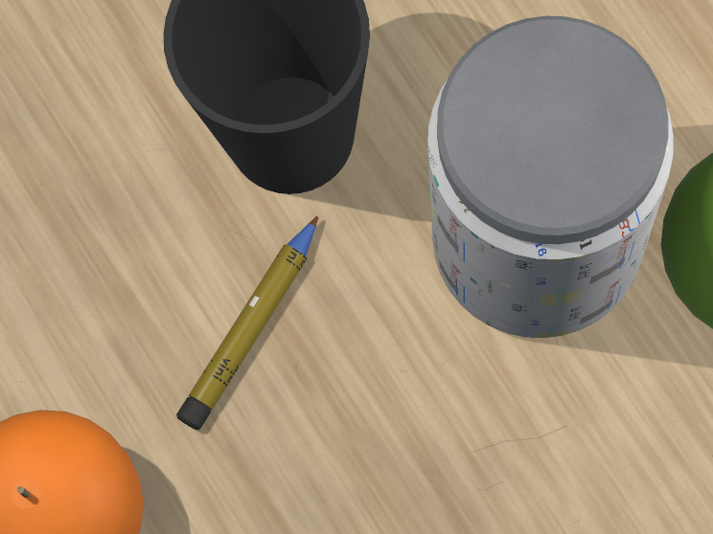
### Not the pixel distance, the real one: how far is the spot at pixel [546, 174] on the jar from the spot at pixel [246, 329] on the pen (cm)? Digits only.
17.5

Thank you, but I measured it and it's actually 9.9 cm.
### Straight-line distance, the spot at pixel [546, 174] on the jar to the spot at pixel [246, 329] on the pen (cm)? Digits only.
9.9

